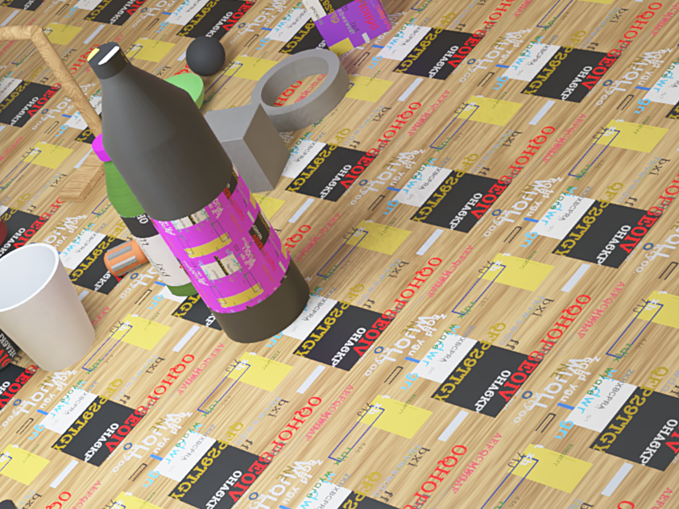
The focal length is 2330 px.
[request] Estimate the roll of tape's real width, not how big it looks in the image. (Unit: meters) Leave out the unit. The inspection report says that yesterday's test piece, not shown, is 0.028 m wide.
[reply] 0.09
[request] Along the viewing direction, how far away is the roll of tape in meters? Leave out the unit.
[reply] 2.31
